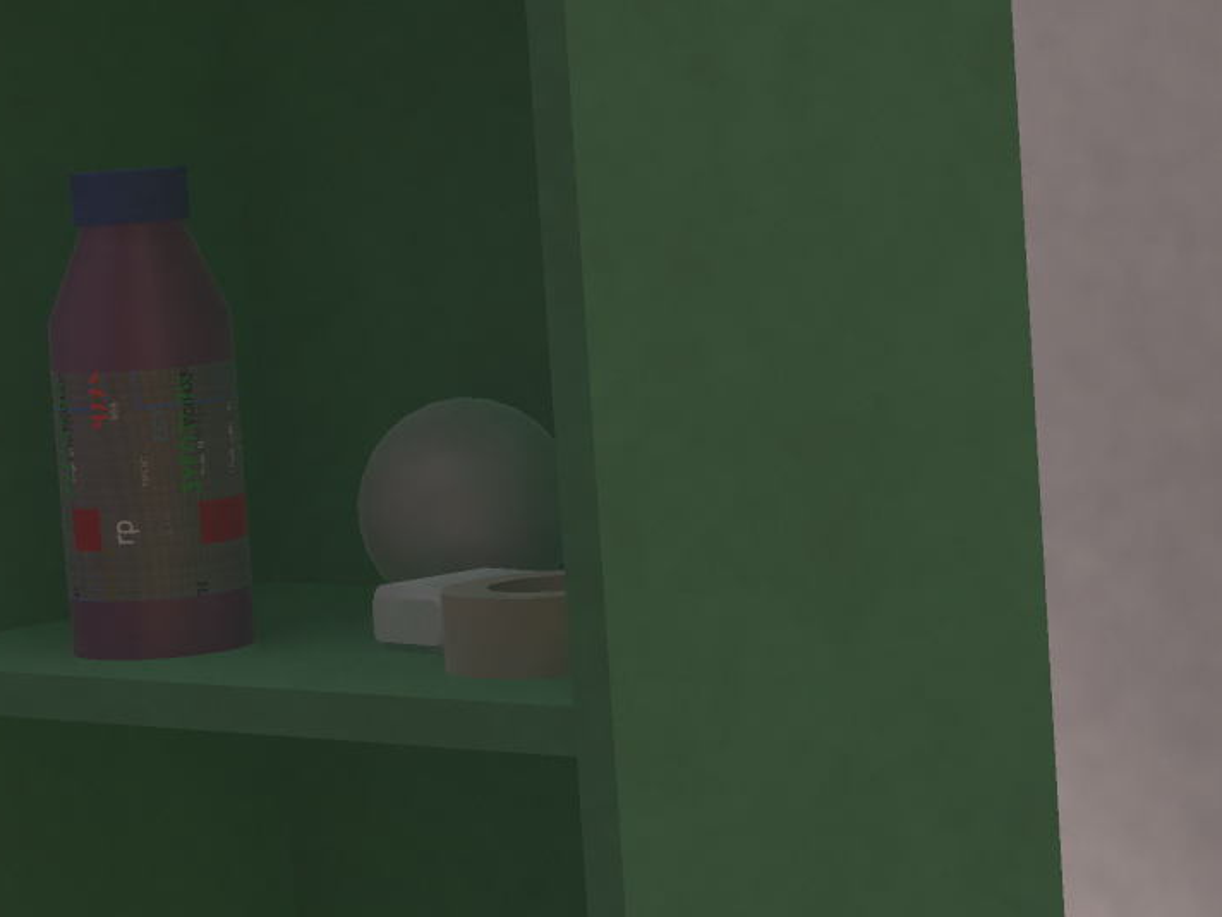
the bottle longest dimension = 0.12 m
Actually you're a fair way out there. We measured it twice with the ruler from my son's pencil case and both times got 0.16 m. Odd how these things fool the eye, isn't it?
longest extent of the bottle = 0.16 m
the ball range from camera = 1.61 m
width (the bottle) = 0.06 m
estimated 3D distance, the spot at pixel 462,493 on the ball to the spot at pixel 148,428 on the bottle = 0.11 m
